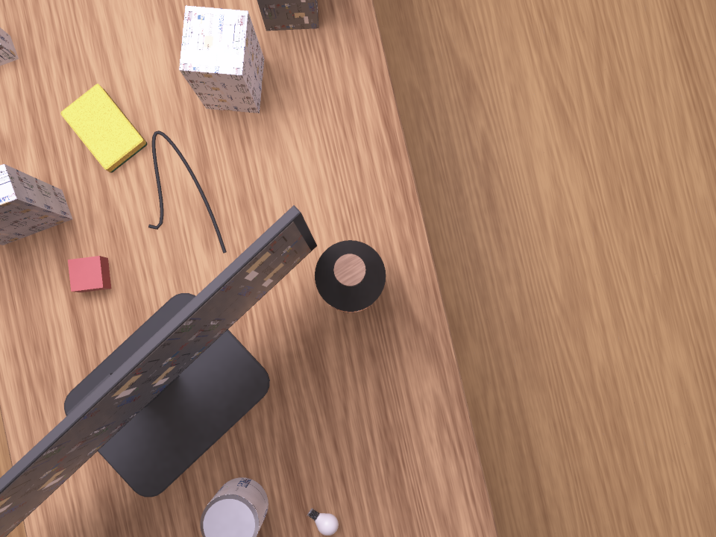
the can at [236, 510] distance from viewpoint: 40.9 inches
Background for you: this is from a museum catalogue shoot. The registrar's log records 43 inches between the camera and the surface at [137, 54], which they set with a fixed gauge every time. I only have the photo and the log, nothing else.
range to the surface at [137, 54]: 43 inches
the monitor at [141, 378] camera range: 28.7 inches
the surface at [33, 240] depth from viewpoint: 42.5 inches
